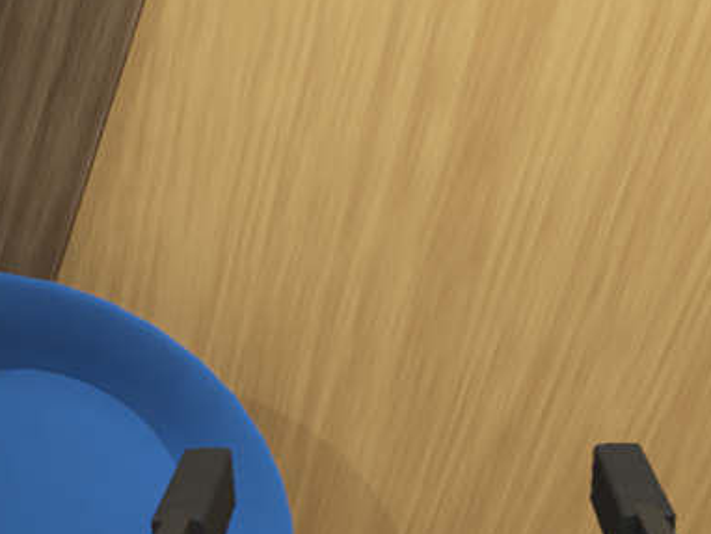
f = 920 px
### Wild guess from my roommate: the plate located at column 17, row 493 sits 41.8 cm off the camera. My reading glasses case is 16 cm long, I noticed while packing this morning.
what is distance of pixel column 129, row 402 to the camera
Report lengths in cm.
Depth: 28.7 cm.

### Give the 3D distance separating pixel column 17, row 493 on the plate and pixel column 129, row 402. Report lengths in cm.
Just about 5.2 cm.

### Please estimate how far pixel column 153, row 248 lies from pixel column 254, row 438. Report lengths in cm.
About 6.4 cm, straight-line.

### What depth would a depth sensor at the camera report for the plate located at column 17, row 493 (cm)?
30.1 cm from the camera.

